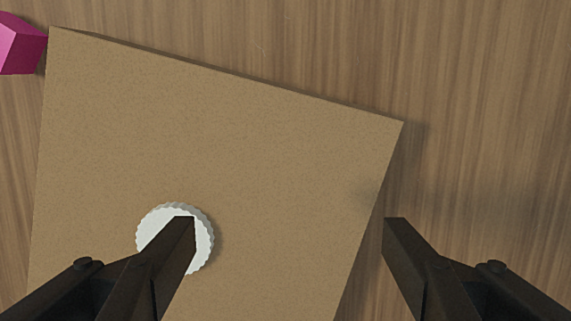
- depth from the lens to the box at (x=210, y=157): 26.3 cm.
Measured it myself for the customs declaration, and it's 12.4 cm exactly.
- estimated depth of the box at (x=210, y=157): 12.4 cm.
